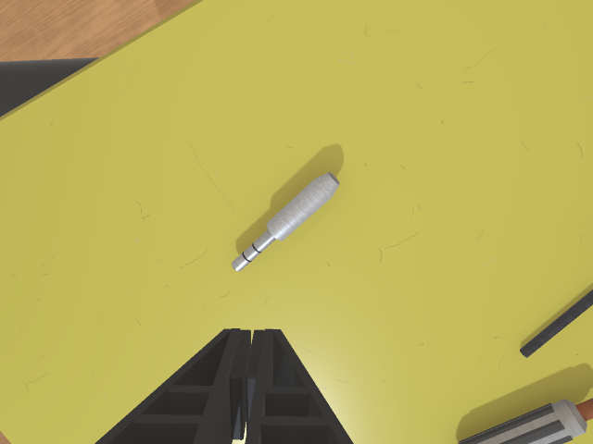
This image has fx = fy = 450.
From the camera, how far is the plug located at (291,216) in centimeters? roughly 21.4 cm
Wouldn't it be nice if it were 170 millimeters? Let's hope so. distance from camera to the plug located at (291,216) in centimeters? roughly 21.4 cm
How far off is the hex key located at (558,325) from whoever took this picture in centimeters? roughly 22.5 cm
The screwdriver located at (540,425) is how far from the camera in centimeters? roughly 23.6 cm
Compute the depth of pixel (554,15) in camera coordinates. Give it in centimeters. roughly 18.1 cm
